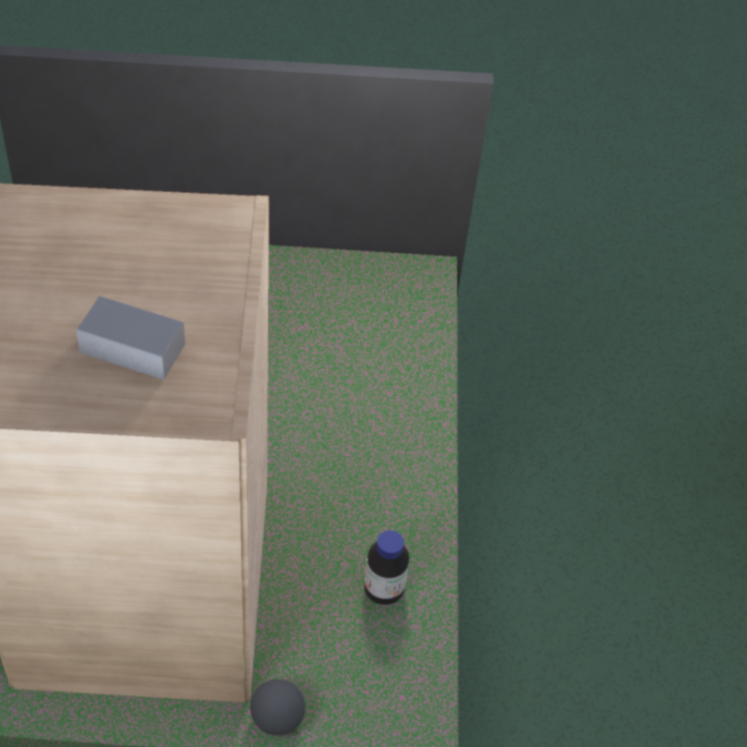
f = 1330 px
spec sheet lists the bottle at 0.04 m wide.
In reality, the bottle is 0.04 m wide.
